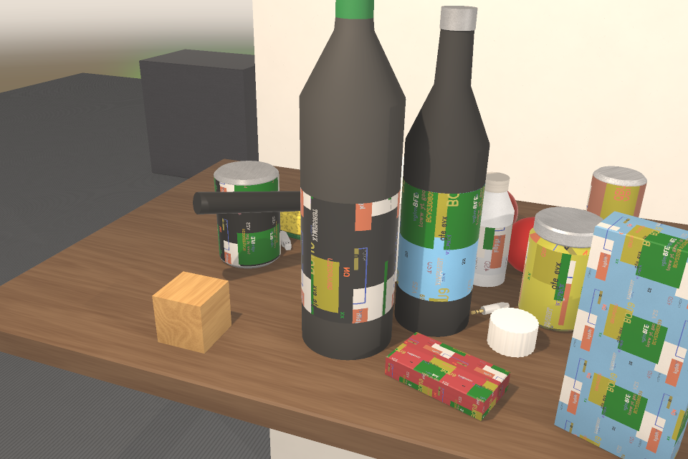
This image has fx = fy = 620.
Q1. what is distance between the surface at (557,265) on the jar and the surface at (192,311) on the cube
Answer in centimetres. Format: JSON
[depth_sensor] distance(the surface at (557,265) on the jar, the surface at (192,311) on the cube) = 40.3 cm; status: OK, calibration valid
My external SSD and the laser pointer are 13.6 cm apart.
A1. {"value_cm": 40.3}

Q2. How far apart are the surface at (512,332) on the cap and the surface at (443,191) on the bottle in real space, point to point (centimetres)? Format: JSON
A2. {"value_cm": 17.3}

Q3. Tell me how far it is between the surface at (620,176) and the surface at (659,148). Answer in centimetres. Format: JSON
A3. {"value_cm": 47.9}

